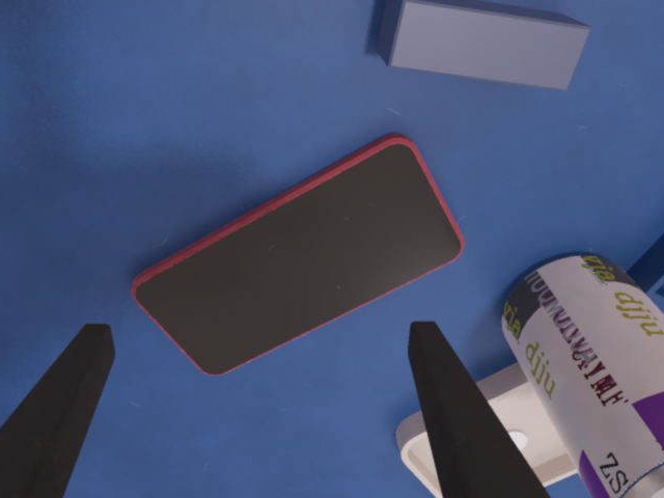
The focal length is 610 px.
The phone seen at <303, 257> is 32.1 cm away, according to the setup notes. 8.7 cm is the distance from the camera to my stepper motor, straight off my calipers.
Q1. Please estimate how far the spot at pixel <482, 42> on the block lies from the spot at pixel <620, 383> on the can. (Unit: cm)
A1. 15.7 cm

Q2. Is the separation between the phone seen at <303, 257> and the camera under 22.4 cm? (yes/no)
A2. No

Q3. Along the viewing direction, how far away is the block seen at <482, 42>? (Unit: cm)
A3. The depth is 25 cm.

